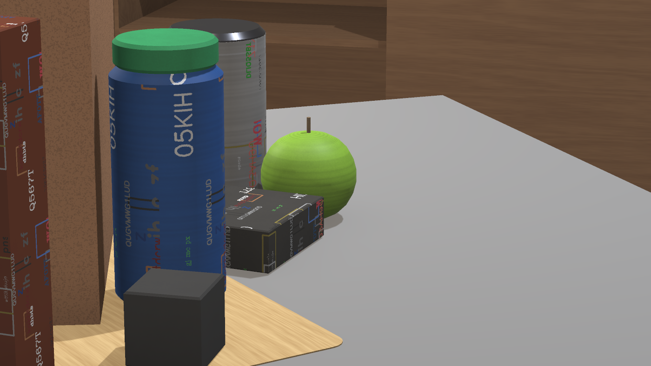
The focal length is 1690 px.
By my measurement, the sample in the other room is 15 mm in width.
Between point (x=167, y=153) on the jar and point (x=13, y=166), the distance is 128 mm.
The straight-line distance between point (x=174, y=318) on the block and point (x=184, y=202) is 90 mm.
